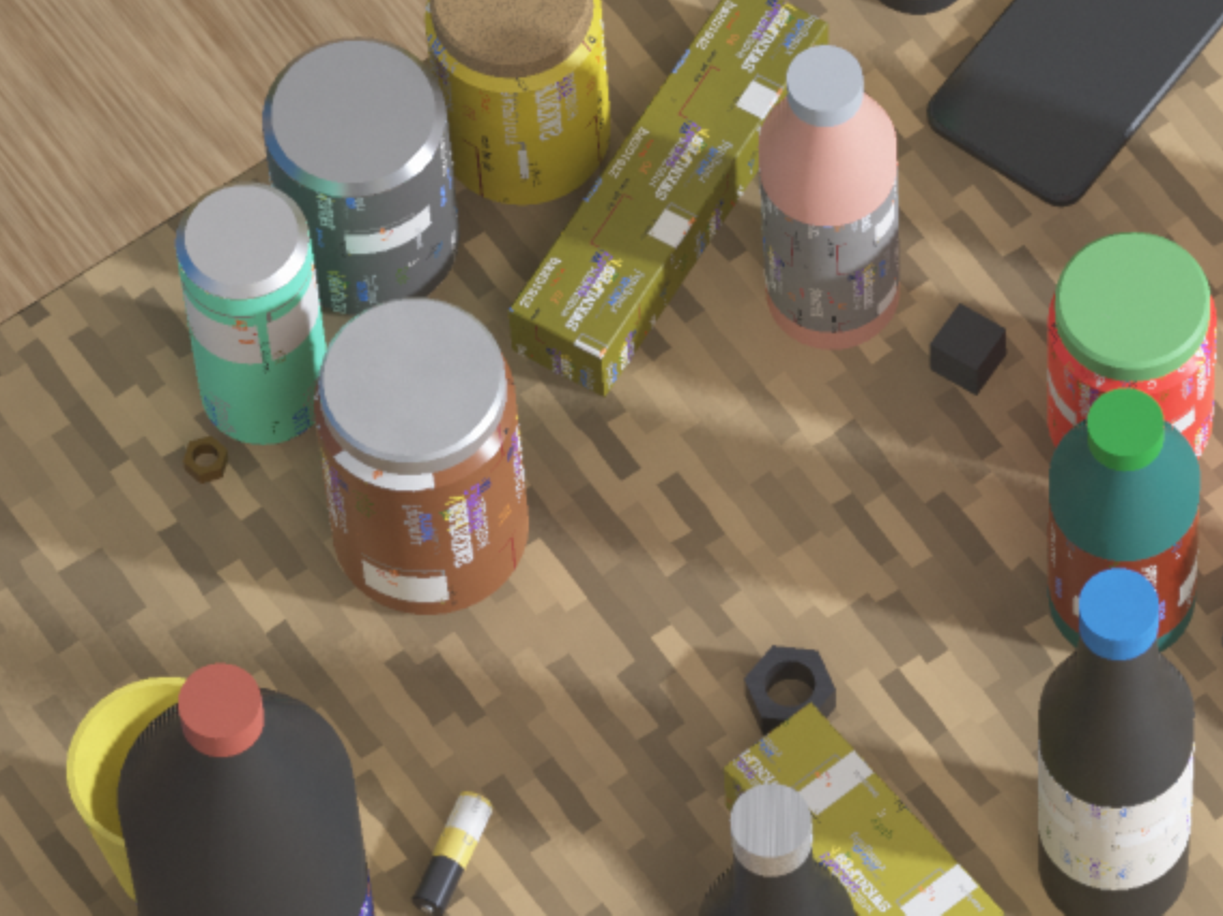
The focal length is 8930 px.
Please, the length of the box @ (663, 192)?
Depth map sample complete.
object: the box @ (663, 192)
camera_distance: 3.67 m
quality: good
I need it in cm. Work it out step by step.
Distance ≈ 367.0 cm (your figure)
Opposite edges: (548, 365), (791, 5)
Size in pixels = √((791 - 548)² + (365 - 5)²) = 434 px
Physical size = distance · size in pixels / focal length = 367.0 · 434 / 8930 = 17.8 cm
